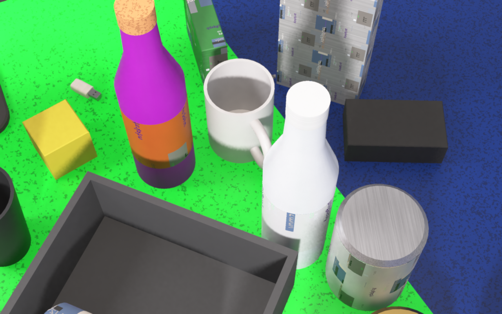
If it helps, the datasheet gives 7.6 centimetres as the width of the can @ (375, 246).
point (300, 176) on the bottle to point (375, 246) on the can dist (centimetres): 9.1
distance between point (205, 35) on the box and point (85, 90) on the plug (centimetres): 15.3
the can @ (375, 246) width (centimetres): 7.6
